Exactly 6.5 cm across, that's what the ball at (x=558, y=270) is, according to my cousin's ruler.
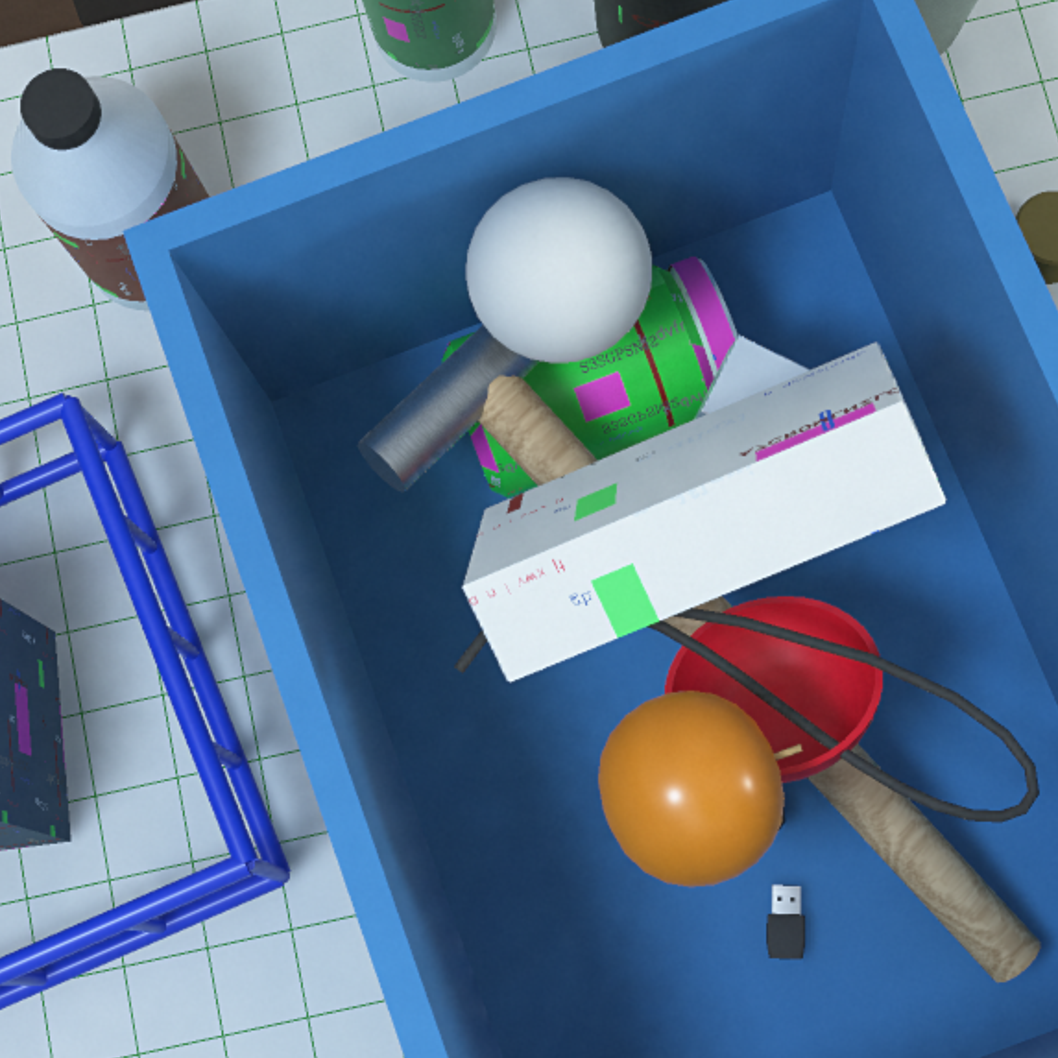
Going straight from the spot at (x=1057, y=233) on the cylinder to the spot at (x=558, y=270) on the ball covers 25.4 cm.
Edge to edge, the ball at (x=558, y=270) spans 6.5 cm.
